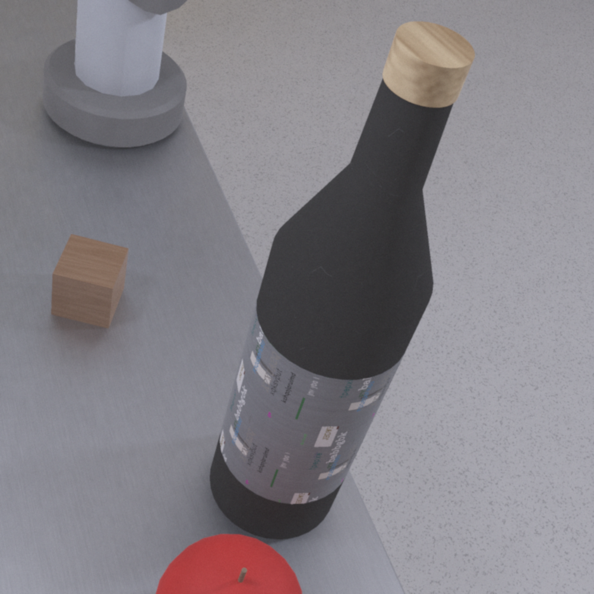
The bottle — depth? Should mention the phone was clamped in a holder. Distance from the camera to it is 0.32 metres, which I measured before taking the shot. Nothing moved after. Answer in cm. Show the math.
Depth ~ 32.0 cm (your figure)
There's nothing to calculate: the depth is 32.0 cm.
